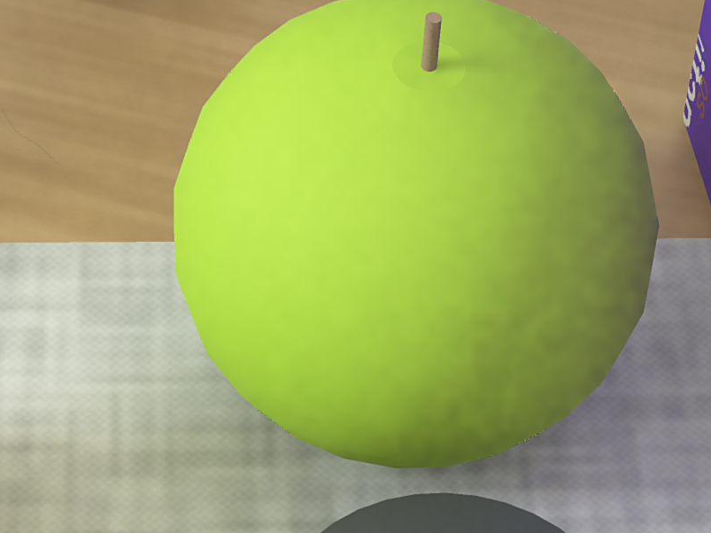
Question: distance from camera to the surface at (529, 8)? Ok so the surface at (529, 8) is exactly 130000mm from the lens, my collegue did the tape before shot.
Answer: That 130000mm doesn't fit this picture. I'd estimate 561mm.

